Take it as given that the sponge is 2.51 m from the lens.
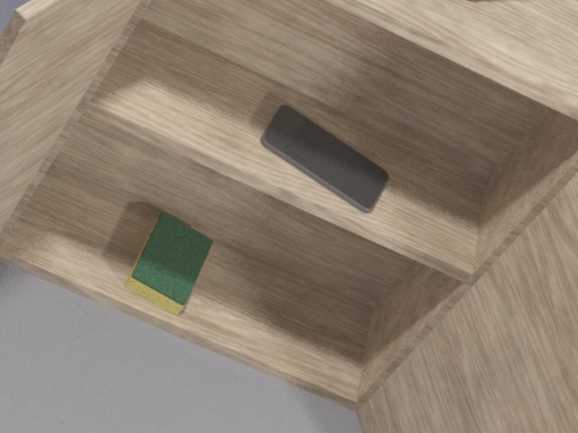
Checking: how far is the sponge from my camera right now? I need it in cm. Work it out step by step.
Distance ≈ 251.0 cm (from the question)
Answer: 251.0 cm
